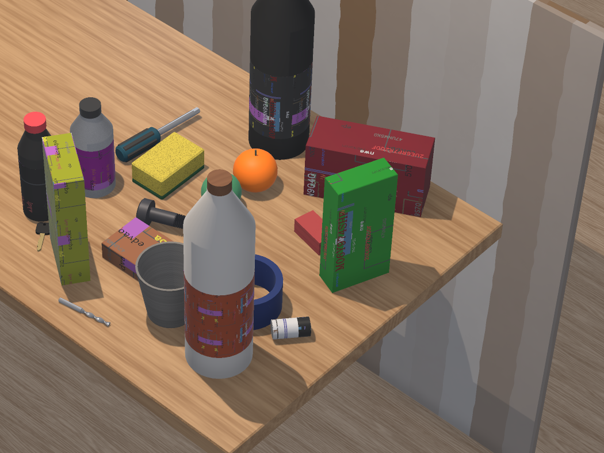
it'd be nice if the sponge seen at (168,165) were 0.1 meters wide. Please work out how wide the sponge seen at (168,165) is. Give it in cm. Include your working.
Depth ≈ 273.4 cm
Edges: (153, 146), (182, 184)
Apparent size = √((182 - 153)² + (184 - 146)²) = 48 px
Focal length ≈ 1940 px
Physical size = depth × apparent size / focal length = 273.4 × 48 / 1940 = 6.8 cm
